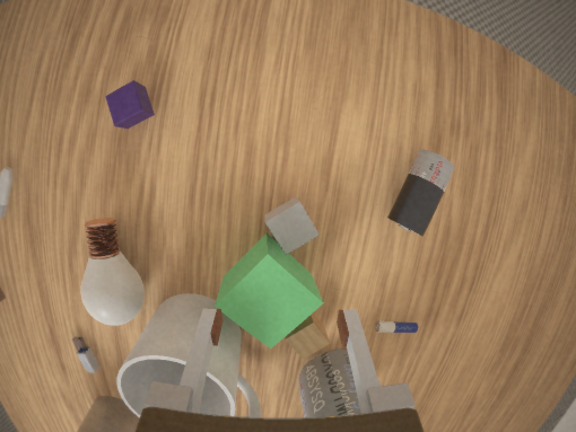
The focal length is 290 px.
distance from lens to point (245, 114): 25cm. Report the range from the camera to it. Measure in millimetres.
250
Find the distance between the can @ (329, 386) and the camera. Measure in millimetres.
250
